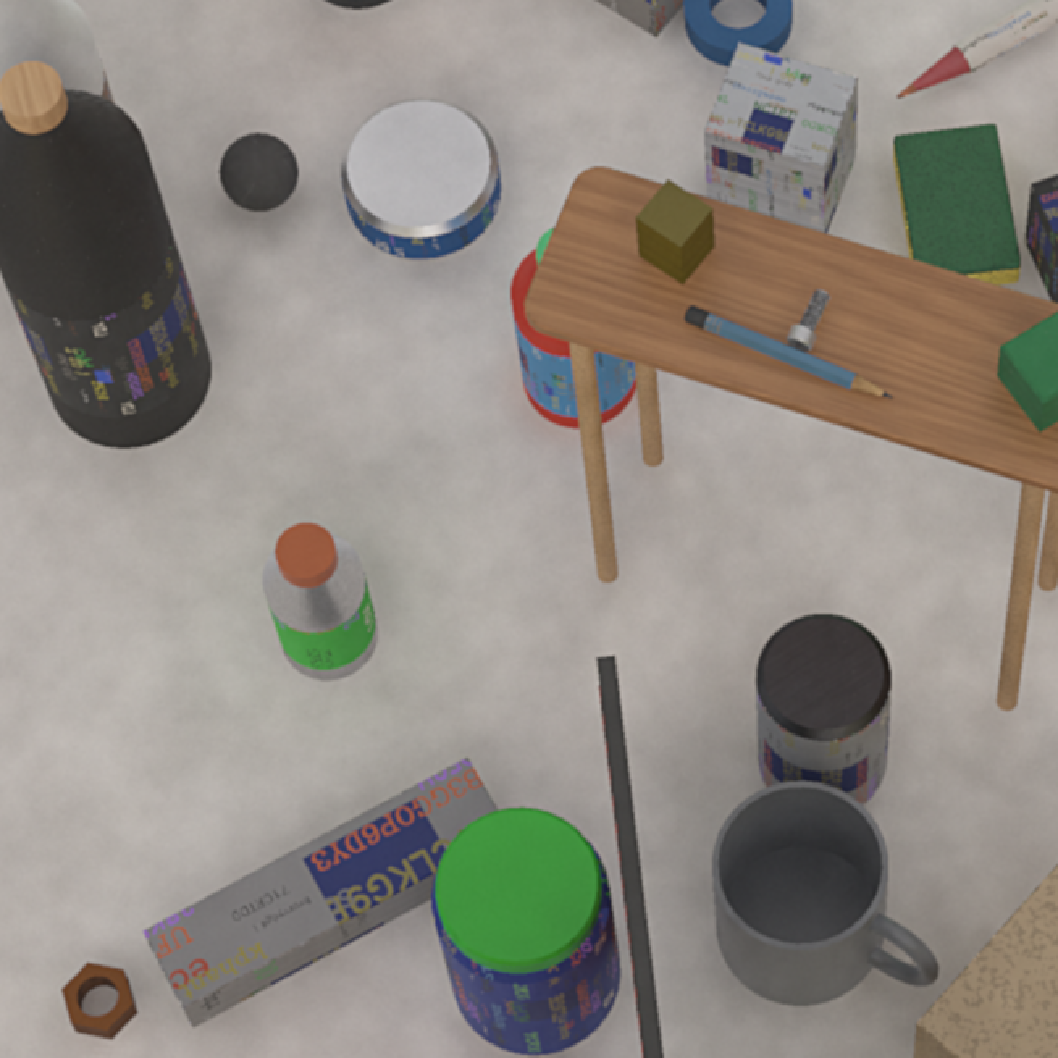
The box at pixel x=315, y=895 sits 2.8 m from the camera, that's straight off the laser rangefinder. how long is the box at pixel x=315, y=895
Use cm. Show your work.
Distance from the camera ~ 280.0 cm (from the question)
Opposite edges: (168, 979), (494, 804)
Apparent size = sqrt((494 - 168)**2 + (979 - 804)**2) = 370 px
Focal length ~ 4090 px
True size = distance from the camera * apparent size / focal length = 280.0 * 370 / 4090 = 25.3 cm
